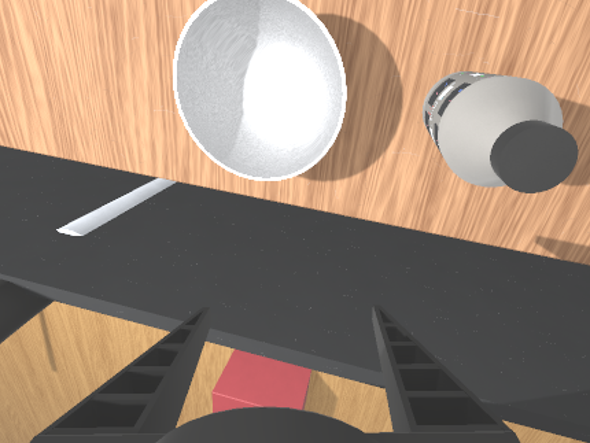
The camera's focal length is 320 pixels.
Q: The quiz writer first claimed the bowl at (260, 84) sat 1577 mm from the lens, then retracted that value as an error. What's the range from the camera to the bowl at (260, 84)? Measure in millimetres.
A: 309 mm
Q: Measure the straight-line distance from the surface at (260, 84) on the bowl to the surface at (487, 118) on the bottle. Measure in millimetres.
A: 218 mm
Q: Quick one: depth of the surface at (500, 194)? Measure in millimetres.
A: 298 mm
